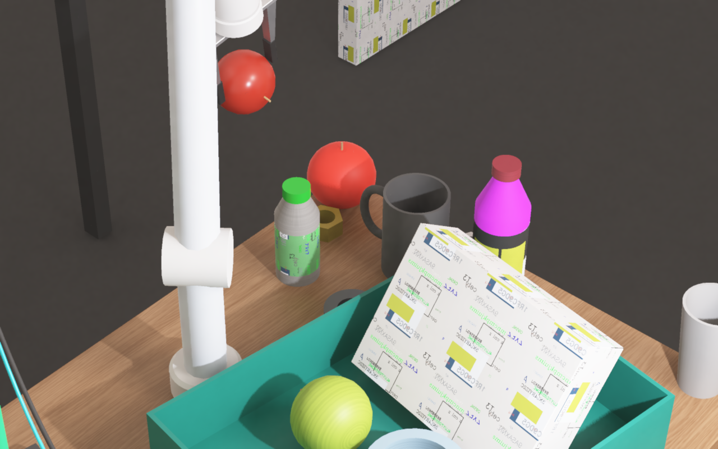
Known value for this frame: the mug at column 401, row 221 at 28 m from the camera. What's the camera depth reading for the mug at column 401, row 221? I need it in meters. About 1.63 m, going by the photo. Is 28 m a typo?
